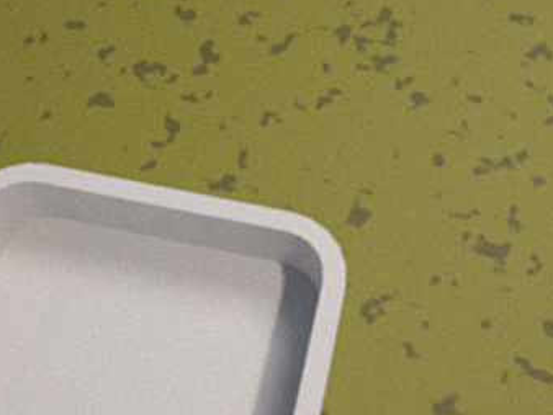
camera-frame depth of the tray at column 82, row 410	198mm.
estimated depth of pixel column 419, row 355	207mm.
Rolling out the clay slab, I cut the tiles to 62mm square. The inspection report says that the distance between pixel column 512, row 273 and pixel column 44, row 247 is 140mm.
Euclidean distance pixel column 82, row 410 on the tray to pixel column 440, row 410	97mm.
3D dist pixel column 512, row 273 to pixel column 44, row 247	140mm.
